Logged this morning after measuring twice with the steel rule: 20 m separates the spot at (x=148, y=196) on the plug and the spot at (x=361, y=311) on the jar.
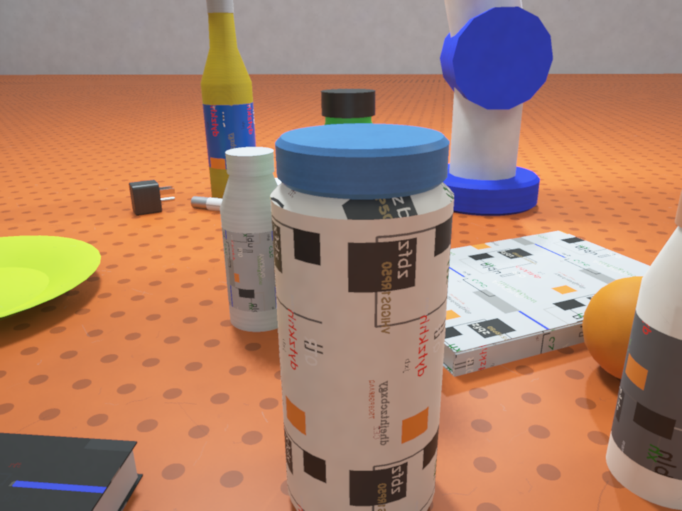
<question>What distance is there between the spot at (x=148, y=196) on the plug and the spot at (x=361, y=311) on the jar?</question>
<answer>It looks closer to 19.9 inches, so I'd double-check that 20 m.</answer>
